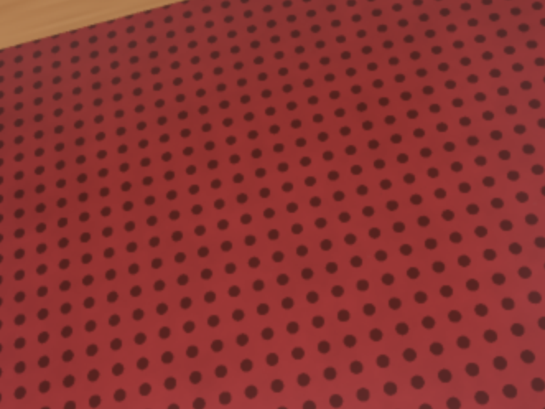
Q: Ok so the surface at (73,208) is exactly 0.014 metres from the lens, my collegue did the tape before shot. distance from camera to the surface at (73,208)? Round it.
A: About 0.94 metres, going by the photo. Is 0.014 metres a typo?
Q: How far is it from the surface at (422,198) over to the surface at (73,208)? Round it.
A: 0.54 metres
